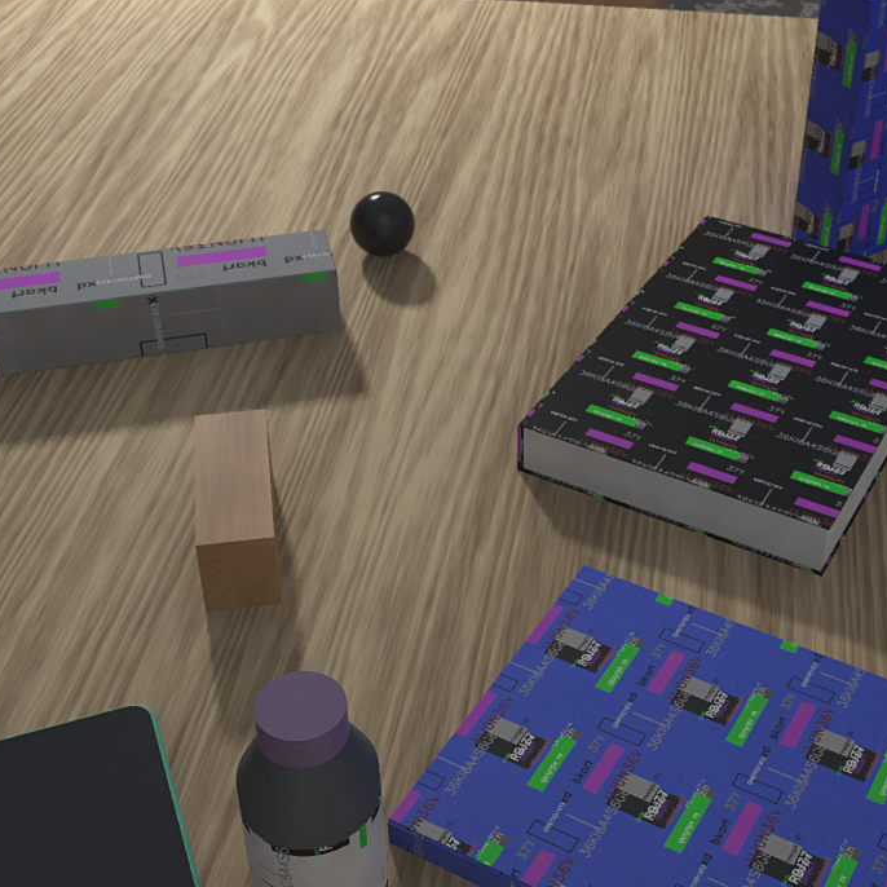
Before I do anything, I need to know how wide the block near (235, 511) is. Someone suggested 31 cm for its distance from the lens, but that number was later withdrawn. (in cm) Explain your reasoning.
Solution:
Distance ≈ 67.9 cm
Endpoints: (196, 513), (274, 507)
Span in the image = sqrt((274 - 196)^2 + (513 - 507)^2) = 78 px
Focal length ≈ 1550 px
True span = distance * span in the image / focal length = 67.9 * 78 / 1550 = 3.4 cm
